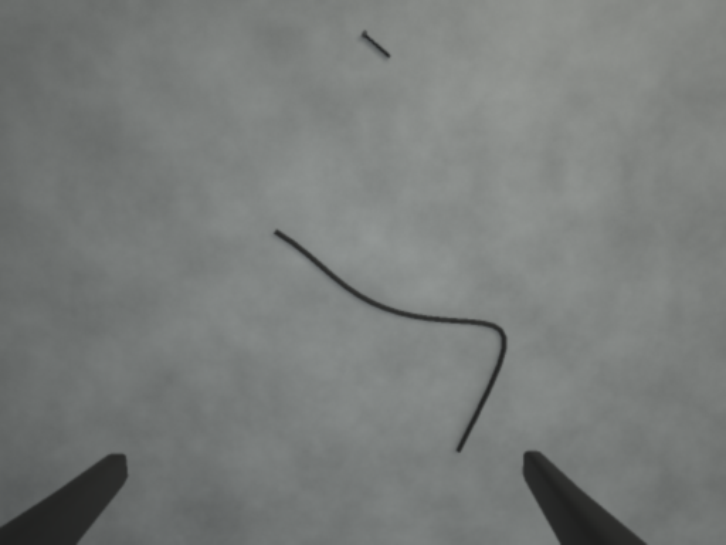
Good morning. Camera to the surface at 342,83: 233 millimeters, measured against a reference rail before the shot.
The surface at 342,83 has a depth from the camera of 233 millimeters.
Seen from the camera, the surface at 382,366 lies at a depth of 260 millimeters.
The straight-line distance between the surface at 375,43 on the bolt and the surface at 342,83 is 27 millimeters.
